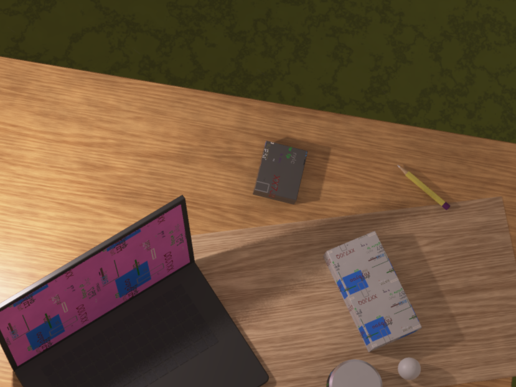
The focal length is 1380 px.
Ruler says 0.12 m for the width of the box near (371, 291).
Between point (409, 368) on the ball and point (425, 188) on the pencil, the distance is 0.39 m.
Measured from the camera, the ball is 2.76 m away.
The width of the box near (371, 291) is 0.12 m.
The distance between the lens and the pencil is 2.88 m.
